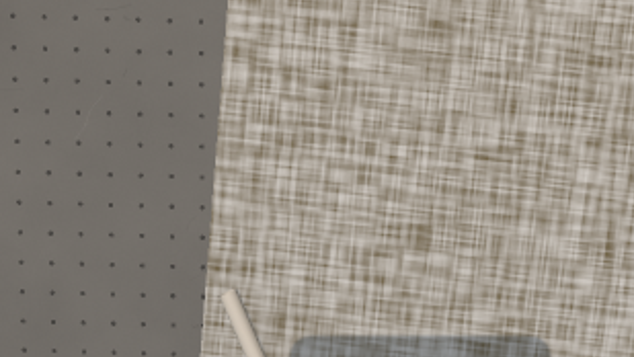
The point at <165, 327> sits 26.3 cm from the camera.
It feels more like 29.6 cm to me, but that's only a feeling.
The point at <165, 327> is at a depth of 26.3 cm.
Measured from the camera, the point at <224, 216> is 25.4 cm away.
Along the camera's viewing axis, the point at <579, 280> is 23.7 cm out.
